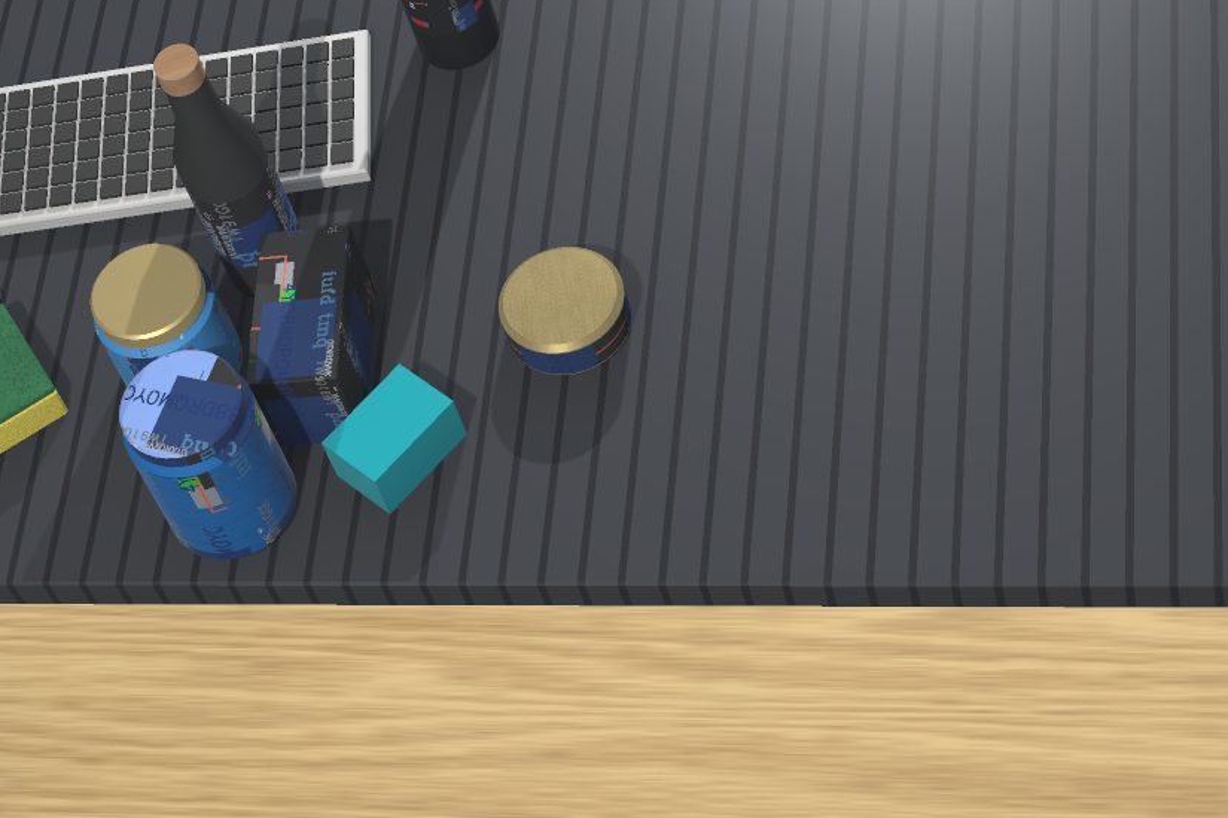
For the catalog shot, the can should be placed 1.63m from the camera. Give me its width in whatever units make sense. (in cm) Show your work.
Distance ≈ 219.0 cm
Edge pixels: (505, 330), (624, 291)
Size in pixels = sqrt((624 - 505)^2 + (330 - 291)^2) = 125 px
Focal length ≈ 3310 px
Actual size = distance * size in pixels / focal length = 219.0 * 125 / 3310 = 8.3 cm
